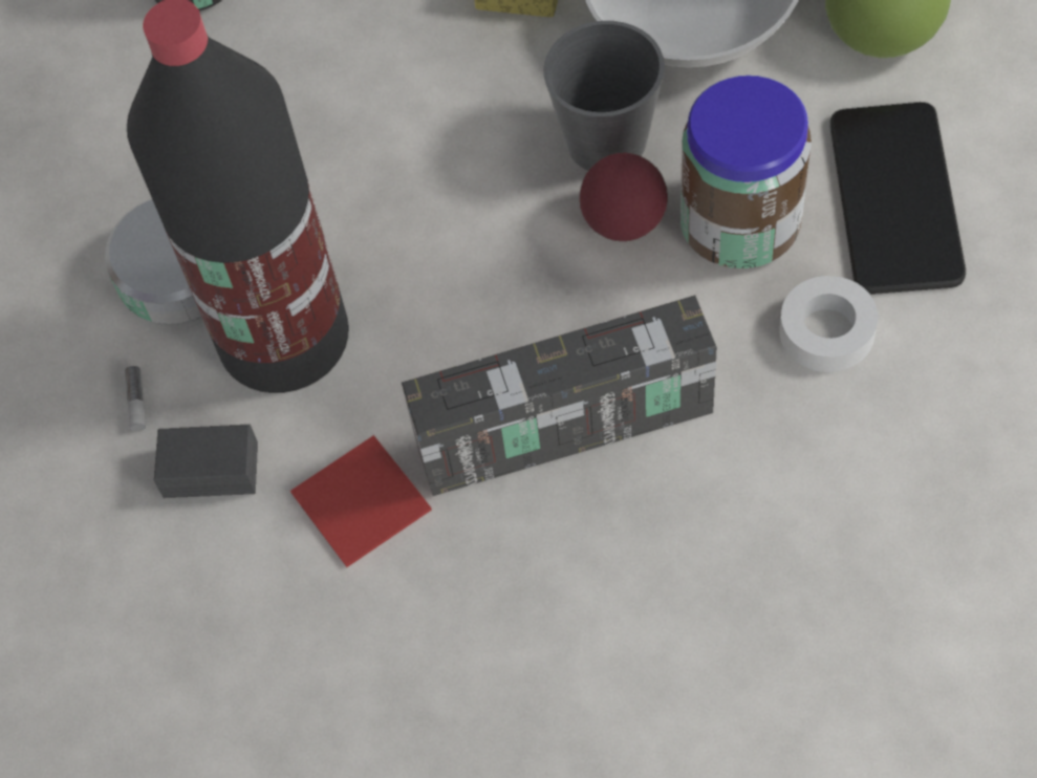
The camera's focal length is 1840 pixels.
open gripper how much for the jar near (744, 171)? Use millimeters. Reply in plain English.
For the jar near (744, 171), the width is 74 millimeters.
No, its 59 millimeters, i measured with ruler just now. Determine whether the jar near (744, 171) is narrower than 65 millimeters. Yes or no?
Yes
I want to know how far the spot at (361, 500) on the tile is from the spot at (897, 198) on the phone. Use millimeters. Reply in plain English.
The segment joining the spot at (361, 500) on the tile and the spot at (897, 198) on the phone has a length of 316 millimeters.
